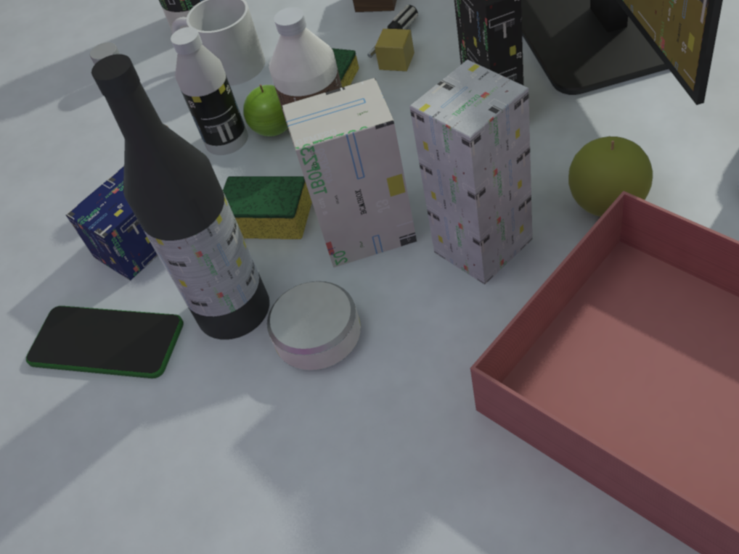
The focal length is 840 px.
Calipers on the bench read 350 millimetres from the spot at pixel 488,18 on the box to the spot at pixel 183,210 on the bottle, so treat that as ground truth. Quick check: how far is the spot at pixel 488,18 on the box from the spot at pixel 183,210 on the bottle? 350 millimetres
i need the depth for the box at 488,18 804 millimetres
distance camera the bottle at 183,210 679 millimetres
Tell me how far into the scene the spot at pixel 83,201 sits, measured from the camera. 870 millimetres
